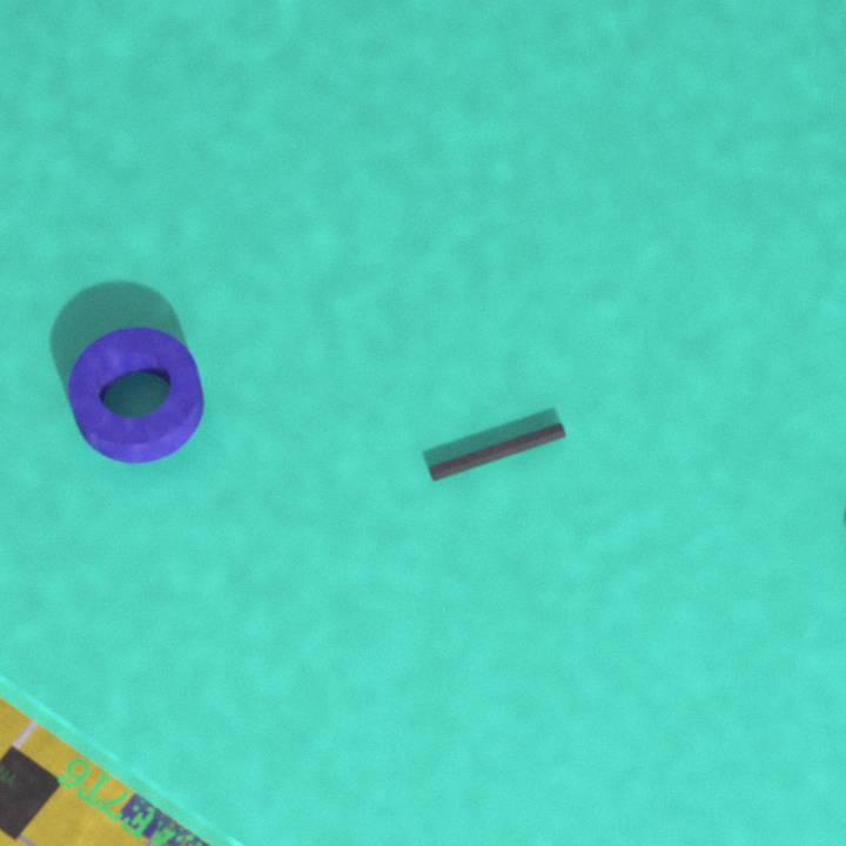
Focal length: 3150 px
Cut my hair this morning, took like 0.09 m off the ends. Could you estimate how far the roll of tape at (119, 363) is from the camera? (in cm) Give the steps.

True span: about 5.7 cm
Endpoints: (73, 411), (200, 379)
Span in the image = sqrt((200 - 73)^2 + (411 - 379)^2) = 131 px
Distance from the camera = focal length * true span / span in the image = 3150 * 5.7 / 131 = 137.1 cm
